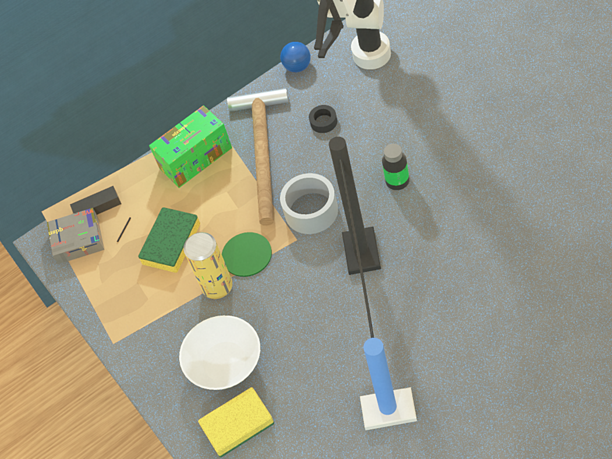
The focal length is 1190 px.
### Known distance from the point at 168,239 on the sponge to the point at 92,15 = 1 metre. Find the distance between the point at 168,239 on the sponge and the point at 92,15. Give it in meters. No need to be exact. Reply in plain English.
You said it's 1 metre.

